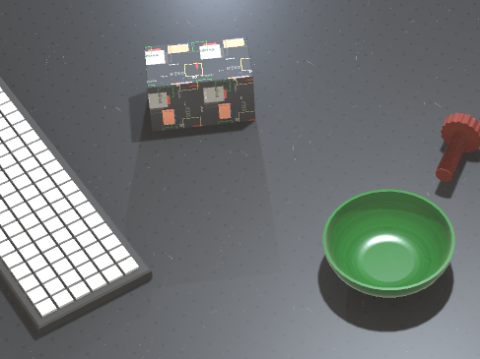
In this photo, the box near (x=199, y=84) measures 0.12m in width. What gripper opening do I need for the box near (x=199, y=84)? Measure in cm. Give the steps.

Physical span = 12.0 cm, as given
There's nothing to calculate: the width is 12.0 cm.
